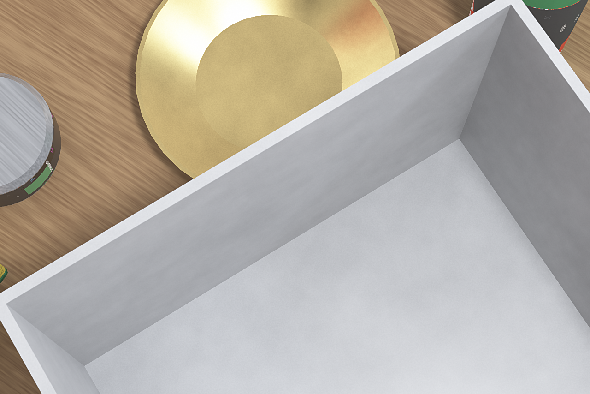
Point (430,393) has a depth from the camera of 78.8 cm.
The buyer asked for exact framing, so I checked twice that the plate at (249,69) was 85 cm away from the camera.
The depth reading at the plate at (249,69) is 85 cm.
